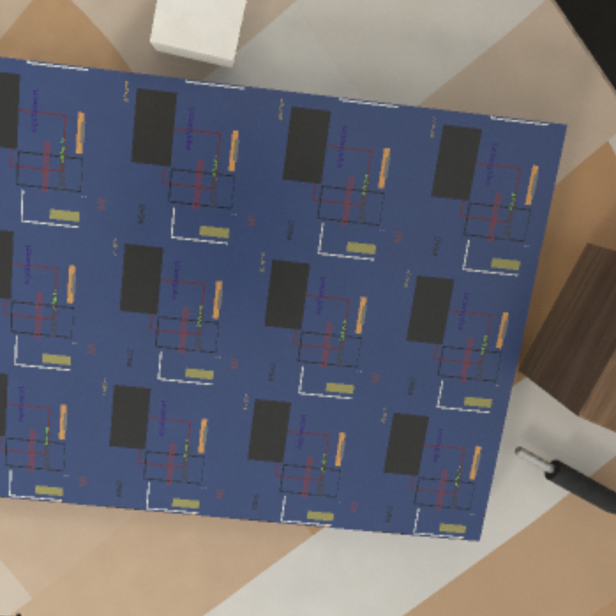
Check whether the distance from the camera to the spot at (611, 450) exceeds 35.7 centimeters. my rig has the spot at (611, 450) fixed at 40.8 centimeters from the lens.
yes
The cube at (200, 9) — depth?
roughly 31 centimeters
